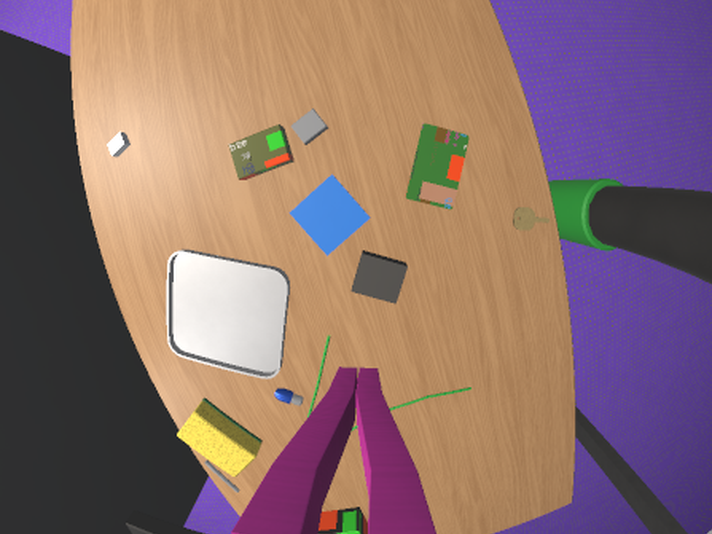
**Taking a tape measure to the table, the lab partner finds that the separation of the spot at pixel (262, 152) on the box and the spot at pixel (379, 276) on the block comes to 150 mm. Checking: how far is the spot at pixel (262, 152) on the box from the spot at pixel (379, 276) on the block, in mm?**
The answer is 150 mm.

